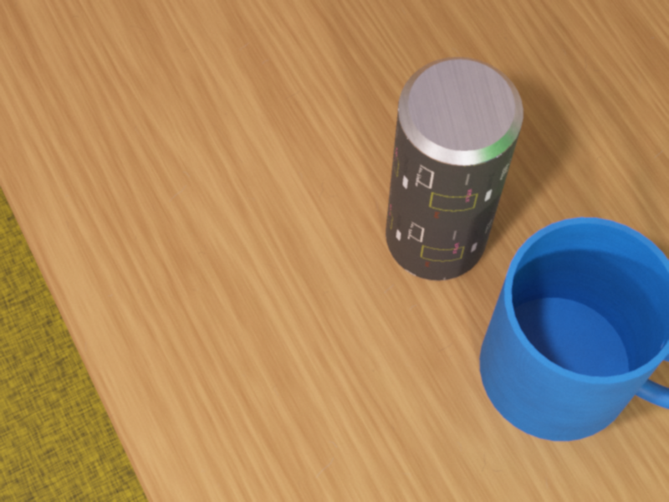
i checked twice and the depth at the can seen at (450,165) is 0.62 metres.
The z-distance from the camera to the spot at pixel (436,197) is 0.66 metres.
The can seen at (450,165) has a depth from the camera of 0.62 metres.
